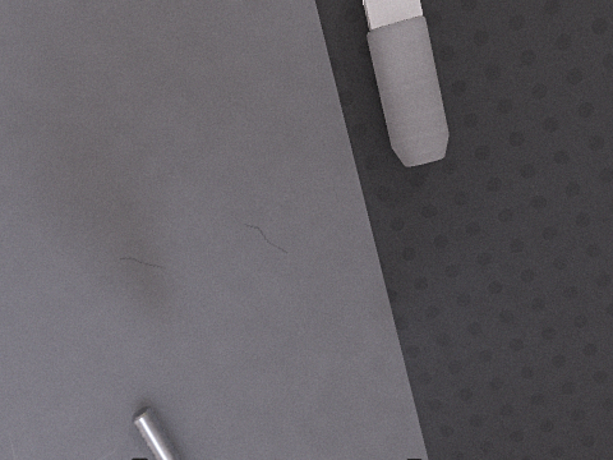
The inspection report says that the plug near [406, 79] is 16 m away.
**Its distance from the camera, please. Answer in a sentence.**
I think there's been a mix-up: it looks like 16 centimetres, not 16 m.

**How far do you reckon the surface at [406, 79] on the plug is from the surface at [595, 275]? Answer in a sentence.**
That's roughly 8.8 centimetres.

